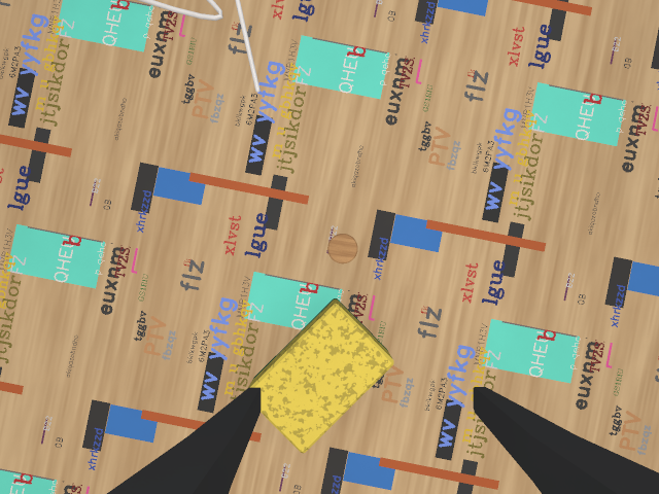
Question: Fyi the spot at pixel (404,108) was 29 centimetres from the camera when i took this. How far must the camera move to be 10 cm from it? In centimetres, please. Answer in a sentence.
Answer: That comes to 19 cm.

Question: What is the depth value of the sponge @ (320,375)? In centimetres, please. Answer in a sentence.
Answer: It's 25.7 cm away.

